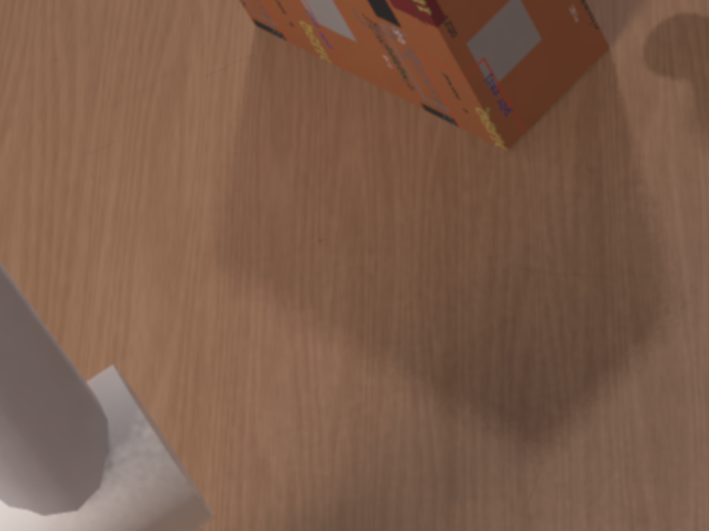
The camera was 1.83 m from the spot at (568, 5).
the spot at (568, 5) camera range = 1.83 m
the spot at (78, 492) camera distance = 1.57 m
